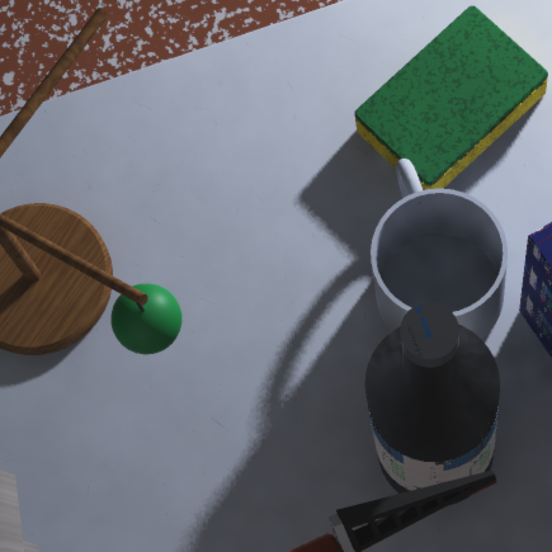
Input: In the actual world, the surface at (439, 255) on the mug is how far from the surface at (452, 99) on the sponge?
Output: about 106 millimetres
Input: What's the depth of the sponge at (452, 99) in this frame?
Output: about 1287 millimetres
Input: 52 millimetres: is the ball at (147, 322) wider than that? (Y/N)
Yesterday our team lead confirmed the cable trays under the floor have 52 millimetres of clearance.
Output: N
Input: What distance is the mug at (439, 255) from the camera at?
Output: about 1287 millimetres
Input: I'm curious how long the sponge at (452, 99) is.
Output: about 119 millimetres
